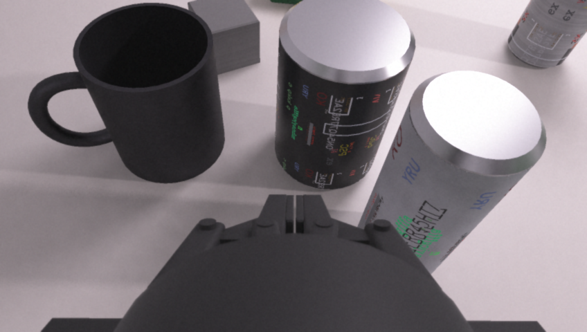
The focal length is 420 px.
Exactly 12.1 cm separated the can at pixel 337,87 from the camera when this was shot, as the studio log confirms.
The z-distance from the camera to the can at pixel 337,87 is 12.1 cm.
